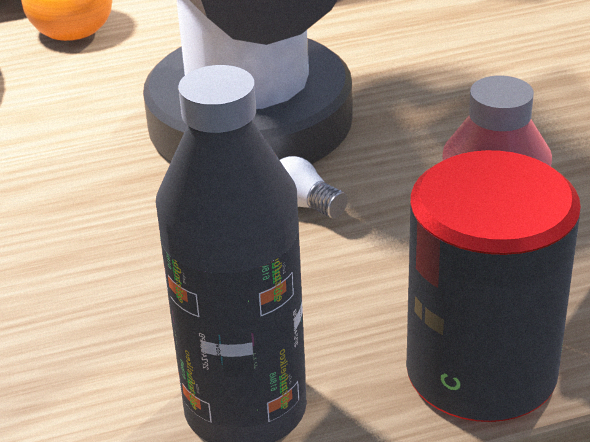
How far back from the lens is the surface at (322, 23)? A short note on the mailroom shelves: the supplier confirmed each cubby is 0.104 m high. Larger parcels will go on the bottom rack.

approx. 0.886 m

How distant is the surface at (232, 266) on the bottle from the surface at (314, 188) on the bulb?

approx. 0.2 m

